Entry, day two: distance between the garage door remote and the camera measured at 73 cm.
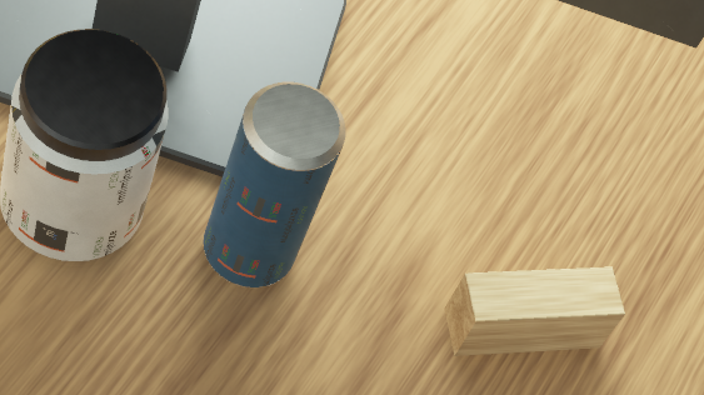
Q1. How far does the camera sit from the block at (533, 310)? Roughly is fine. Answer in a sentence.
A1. The camera is separated from the block at (533, 310) by 97 cm.

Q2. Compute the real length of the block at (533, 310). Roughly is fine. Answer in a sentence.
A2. The span of the block at (533, 310) along its longest direction is 10 cm.

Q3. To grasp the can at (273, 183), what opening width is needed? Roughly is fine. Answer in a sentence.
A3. The can at (273, 183) measures 5 cm across.

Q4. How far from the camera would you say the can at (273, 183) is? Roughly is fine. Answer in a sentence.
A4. The camera sees the can at (273, 183) at a depth of 89 cm.

